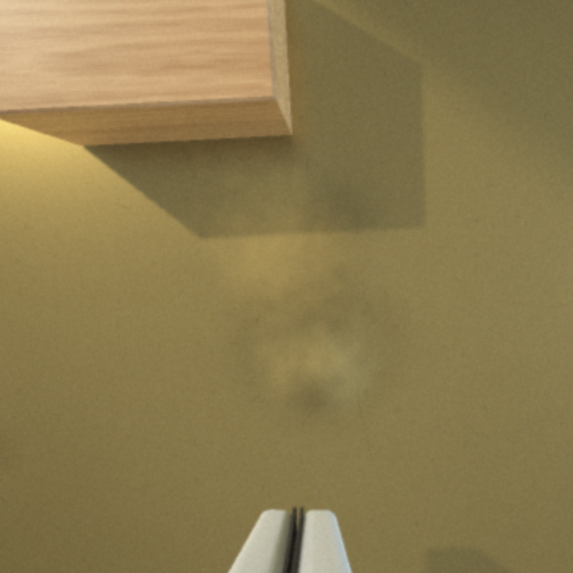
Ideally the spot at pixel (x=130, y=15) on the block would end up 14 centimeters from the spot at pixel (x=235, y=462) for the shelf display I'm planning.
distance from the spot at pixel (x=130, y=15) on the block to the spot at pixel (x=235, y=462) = 13.9 centimeters.
